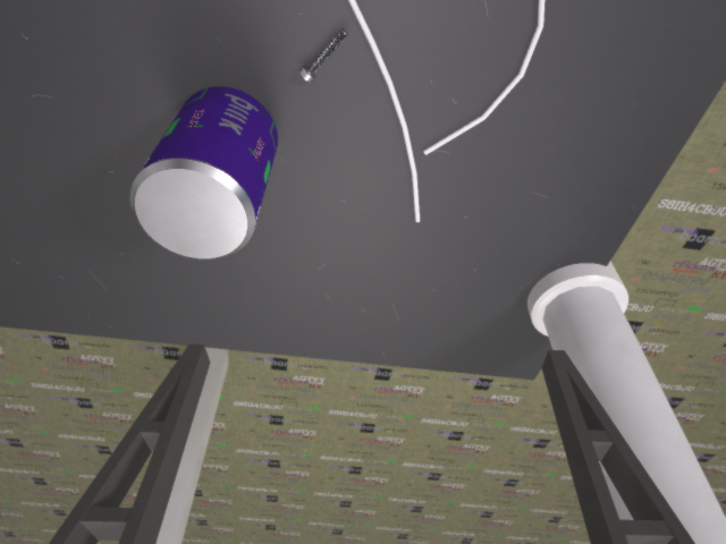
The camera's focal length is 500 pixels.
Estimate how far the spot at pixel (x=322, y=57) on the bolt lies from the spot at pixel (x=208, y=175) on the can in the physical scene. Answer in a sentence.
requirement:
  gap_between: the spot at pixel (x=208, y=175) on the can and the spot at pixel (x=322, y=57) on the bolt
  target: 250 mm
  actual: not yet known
Taking depth into account, the spot at pixel (x=208, y=175) on the can and the spot at pixel (x=322, y=57) on the bolt are 121 mm apart.
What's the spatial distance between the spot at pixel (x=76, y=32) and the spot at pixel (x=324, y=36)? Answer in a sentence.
Going straight from the spot at pixel (x=76, y=32) to the spot at pixel (x=324, y=36) covers 166 mm.
